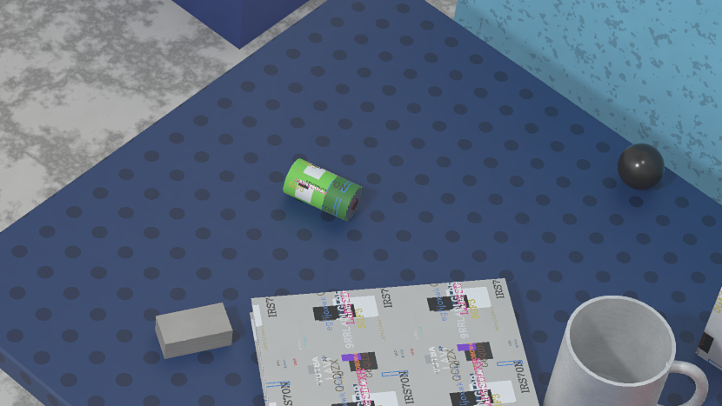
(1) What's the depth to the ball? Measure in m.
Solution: 1.75
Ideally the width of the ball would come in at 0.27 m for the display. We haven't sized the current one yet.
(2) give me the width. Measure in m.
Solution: 0.04
